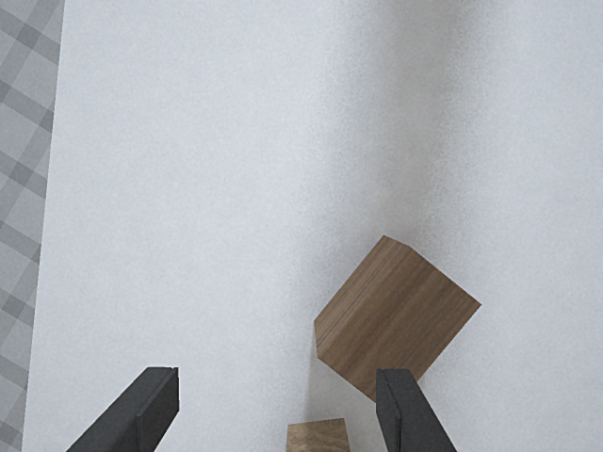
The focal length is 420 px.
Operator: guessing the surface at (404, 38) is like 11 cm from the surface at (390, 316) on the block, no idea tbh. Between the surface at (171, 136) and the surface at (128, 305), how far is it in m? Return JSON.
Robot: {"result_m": 0.083}
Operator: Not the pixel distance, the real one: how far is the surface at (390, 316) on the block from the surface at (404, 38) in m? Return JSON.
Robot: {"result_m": 0.127}
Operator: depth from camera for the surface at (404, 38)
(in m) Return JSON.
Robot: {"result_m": 0.191}
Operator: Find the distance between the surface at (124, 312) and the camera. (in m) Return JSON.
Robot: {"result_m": 0.199}
